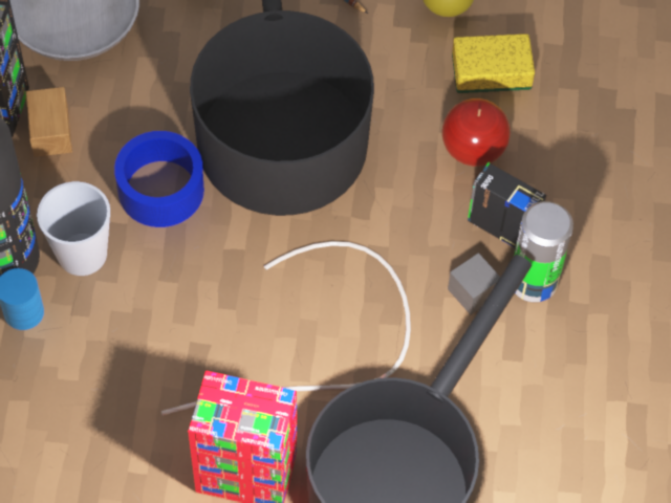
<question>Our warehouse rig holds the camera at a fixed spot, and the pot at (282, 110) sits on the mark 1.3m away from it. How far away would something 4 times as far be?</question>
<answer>5.2m.</answer>
